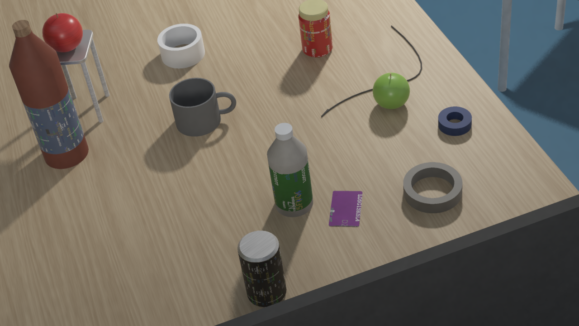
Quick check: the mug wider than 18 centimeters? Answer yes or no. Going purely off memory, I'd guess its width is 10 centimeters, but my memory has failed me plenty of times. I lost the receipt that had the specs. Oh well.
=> no
